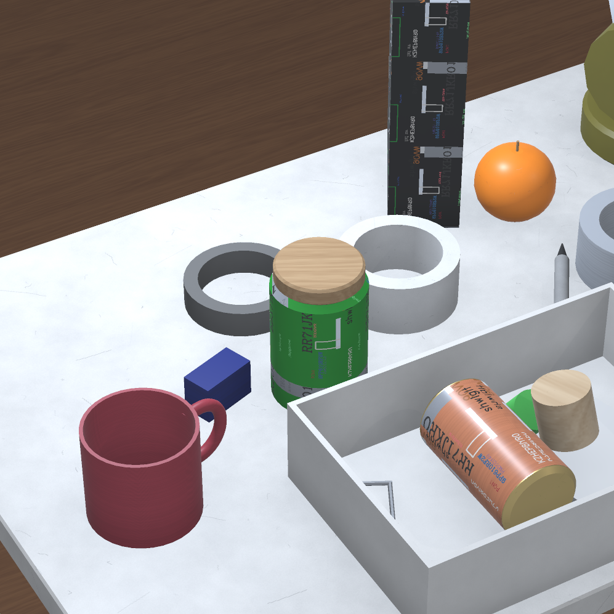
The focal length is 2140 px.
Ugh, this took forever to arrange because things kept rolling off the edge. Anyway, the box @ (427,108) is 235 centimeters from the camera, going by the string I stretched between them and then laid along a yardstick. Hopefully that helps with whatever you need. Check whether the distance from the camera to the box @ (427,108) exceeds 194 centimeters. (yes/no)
yes

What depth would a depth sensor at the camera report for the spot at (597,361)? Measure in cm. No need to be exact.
about 226 centimeters

